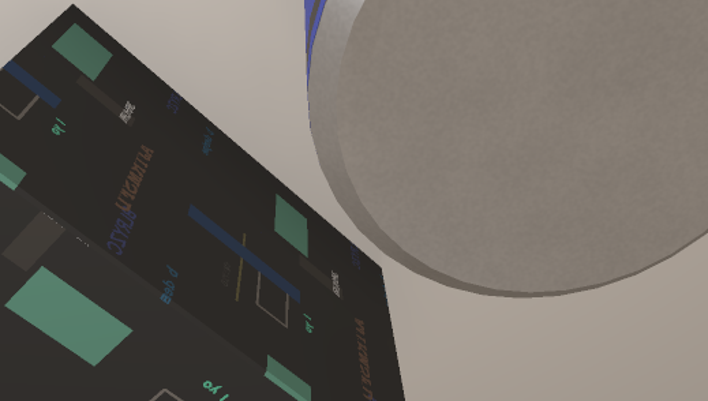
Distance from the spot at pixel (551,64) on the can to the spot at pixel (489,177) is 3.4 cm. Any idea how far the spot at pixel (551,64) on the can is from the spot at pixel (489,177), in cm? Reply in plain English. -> The 3D distance between the spot at pixel (551,64) on the can and the spot at pixel (489,177) comes to 3.4 cm.
